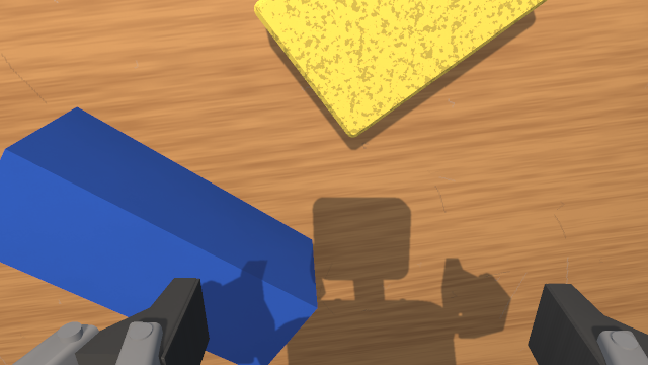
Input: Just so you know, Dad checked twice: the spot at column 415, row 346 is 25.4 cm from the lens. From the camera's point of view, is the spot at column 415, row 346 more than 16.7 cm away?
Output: Yes.
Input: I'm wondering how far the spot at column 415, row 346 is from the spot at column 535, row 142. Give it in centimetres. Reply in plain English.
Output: The direct distance between the spot at column 535, row 142 and the spot at column 415, row 346 works out to 13.5 cm.
